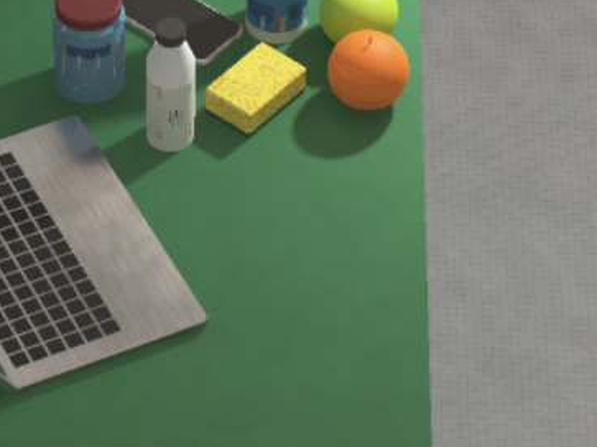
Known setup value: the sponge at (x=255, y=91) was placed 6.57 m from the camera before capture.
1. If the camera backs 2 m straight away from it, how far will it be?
8.57 m
